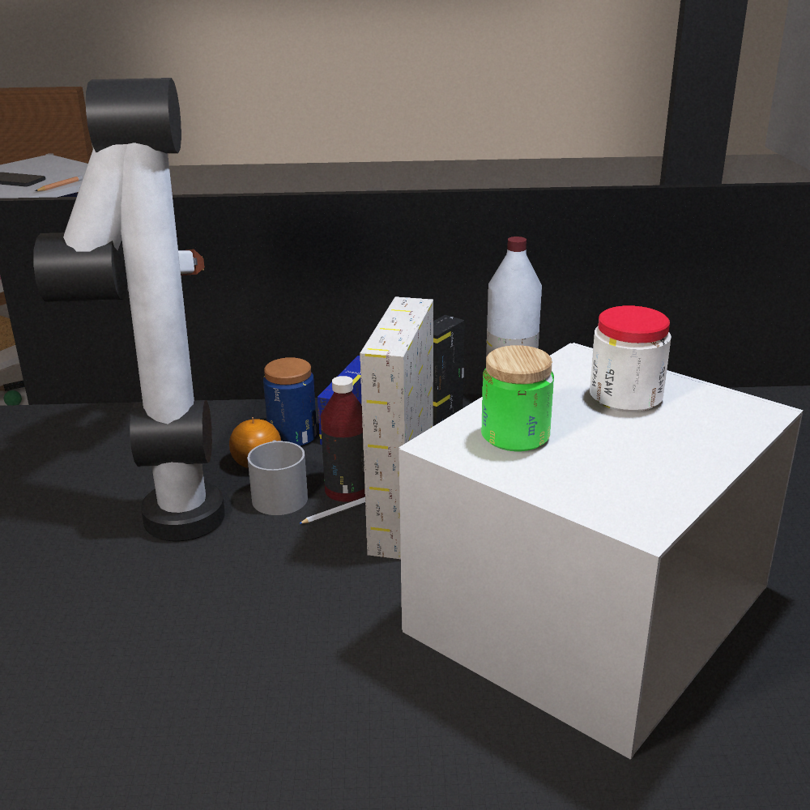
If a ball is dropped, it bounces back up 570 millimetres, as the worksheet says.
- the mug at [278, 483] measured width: 81 millimetres
